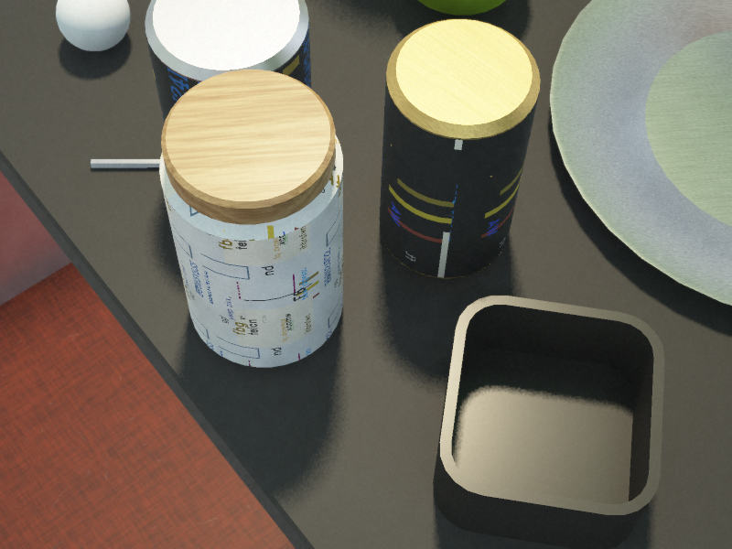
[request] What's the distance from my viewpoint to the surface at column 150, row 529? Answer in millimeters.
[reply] 1393 millimetres
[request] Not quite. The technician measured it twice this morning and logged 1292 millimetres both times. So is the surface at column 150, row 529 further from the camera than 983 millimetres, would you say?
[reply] Yep
